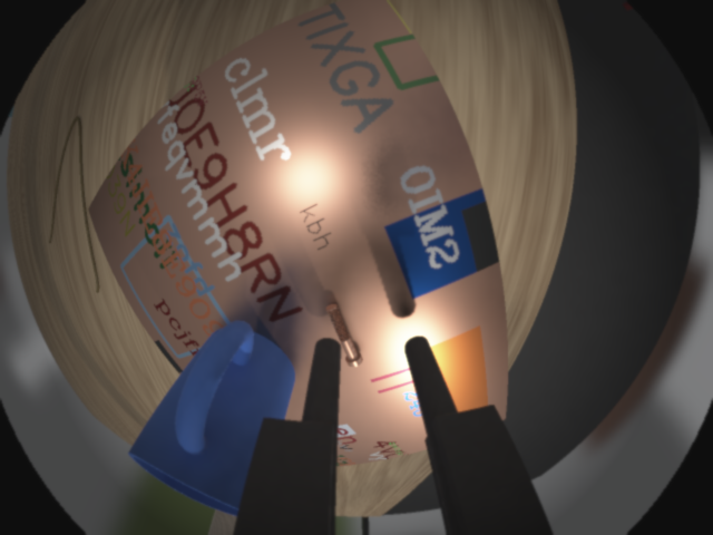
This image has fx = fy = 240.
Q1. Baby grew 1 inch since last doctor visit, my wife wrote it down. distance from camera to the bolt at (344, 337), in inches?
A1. 4.6

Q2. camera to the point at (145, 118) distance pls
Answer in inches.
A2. 3.1

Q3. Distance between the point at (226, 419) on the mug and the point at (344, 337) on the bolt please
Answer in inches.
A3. 2.8

